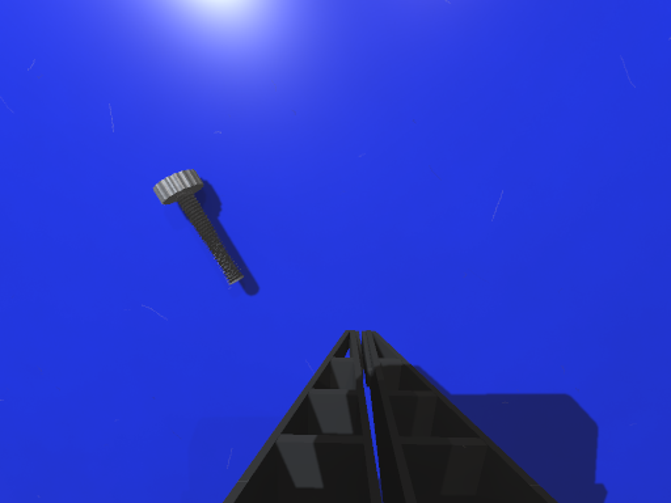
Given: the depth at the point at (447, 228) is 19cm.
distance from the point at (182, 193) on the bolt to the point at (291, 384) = 14cm
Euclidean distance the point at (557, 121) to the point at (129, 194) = 25cm
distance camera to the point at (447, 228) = 19cm
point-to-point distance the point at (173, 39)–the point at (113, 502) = 31cm
